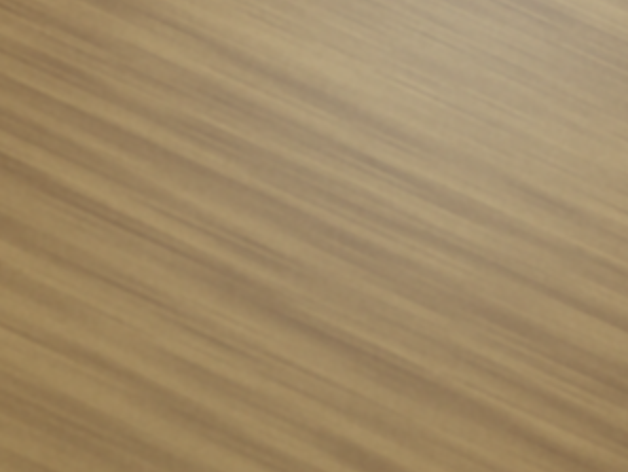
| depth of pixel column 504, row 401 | 212 millimeters. |
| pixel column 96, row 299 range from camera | 205 millimeters. |
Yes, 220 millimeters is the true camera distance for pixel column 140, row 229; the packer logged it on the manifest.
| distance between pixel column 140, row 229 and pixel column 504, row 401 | 62 millimeters. |
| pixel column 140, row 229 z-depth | 220 millimeters. |
